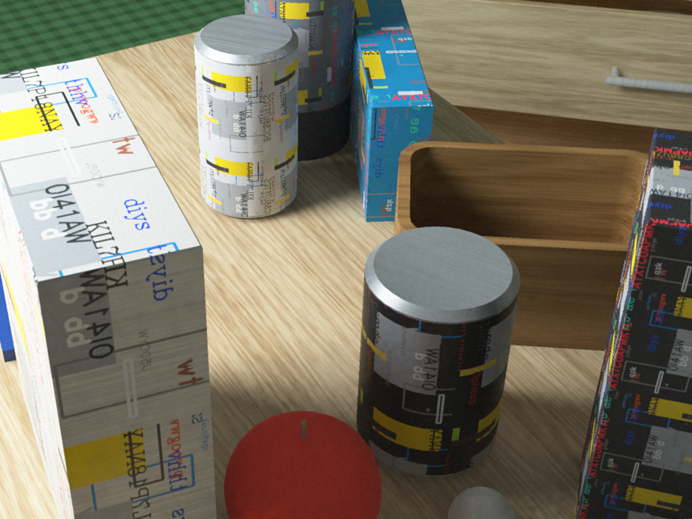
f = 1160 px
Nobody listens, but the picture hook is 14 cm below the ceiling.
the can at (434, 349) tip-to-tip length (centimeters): 12.6
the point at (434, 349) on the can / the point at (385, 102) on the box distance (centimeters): 23.6
